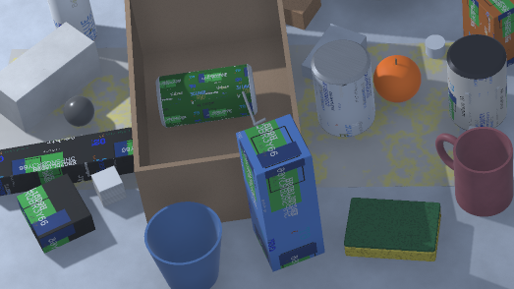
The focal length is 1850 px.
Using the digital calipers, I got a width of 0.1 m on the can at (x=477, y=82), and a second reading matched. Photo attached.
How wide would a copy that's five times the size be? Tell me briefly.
It works out to 0.5 m.
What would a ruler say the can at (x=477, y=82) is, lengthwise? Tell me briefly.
It's 0.16 m long.
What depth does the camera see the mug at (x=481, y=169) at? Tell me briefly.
It's 3.19 m away.
